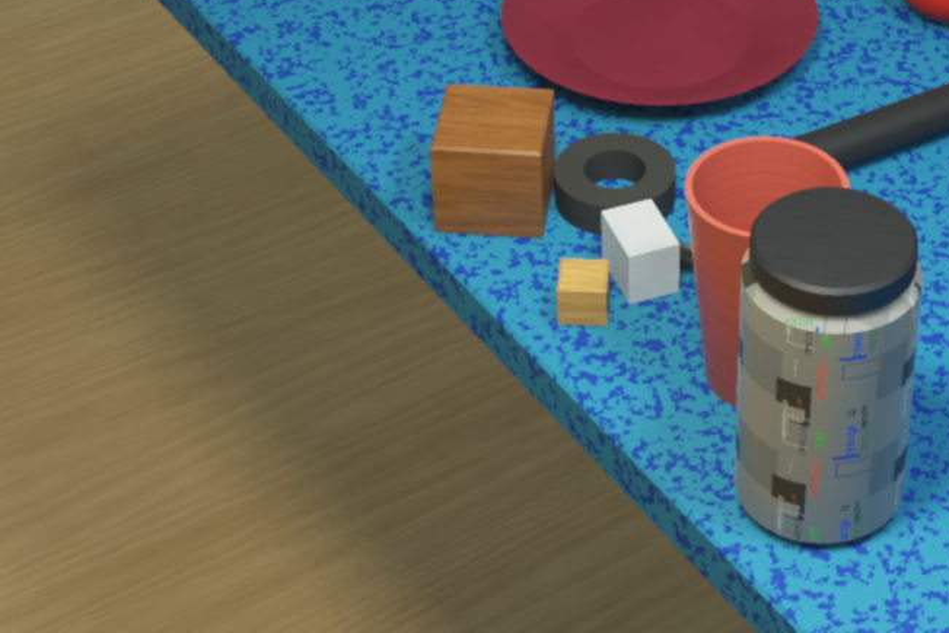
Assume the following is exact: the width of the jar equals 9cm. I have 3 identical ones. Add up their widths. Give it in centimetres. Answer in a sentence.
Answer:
Going by the figure you gave, it's 27cm.
